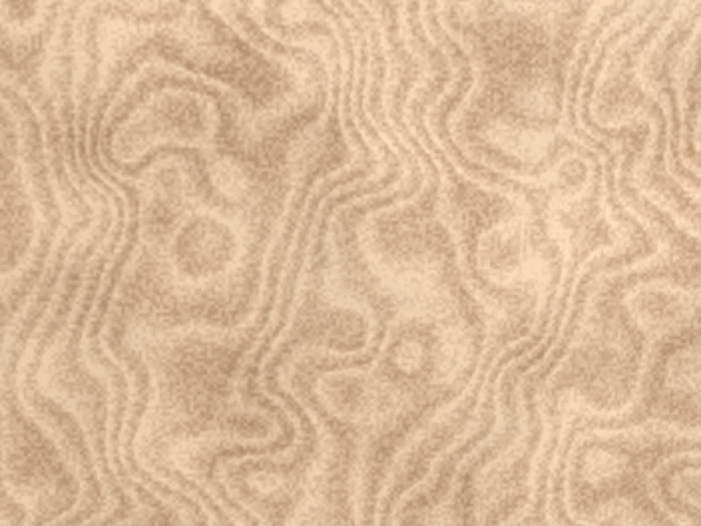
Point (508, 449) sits 58 cm from the camera.
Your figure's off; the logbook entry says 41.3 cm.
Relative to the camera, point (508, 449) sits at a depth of 41.3 cm.
